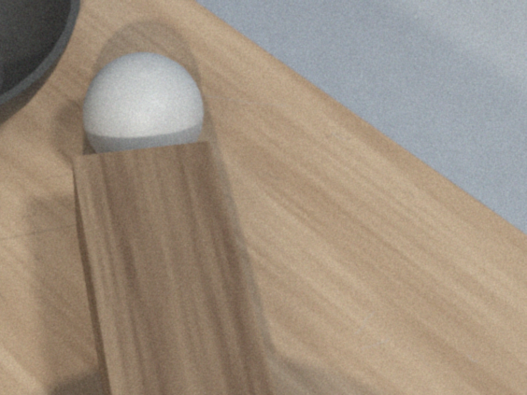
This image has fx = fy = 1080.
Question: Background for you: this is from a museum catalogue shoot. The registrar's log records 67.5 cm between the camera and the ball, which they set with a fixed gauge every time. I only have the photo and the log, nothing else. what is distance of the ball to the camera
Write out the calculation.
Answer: Depth ≈ 67.5 cm (as stated)
So the depth is 67.5 cm.
